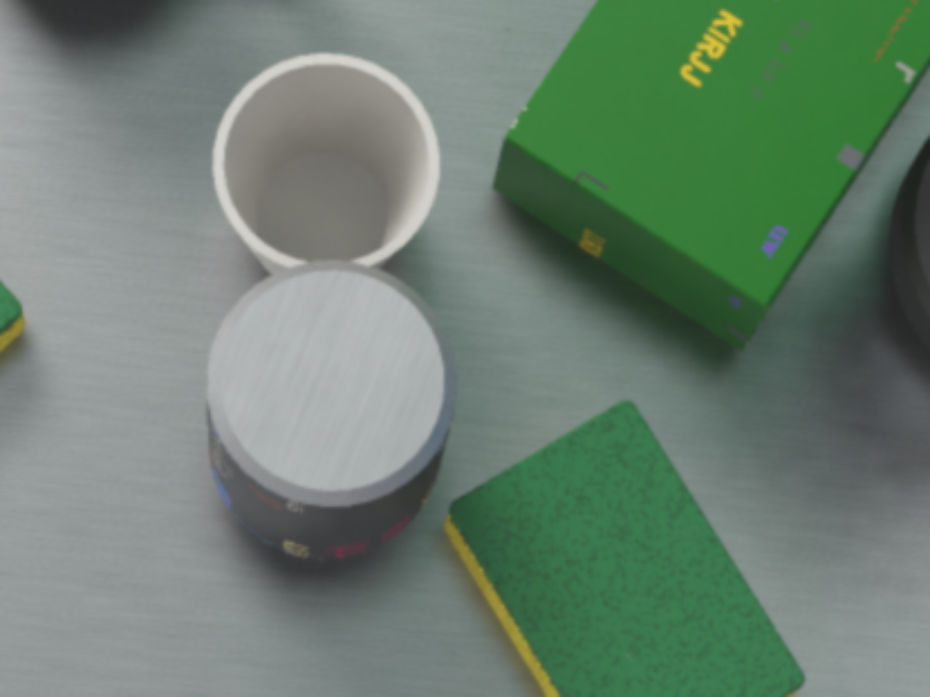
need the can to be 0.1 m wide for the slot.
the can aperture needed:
0.07 m.
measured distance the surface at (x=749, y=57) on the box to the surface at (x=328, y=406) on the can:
0.18 m.
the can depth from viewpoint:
1.36 m.
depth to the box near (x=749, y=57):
1.43 m.
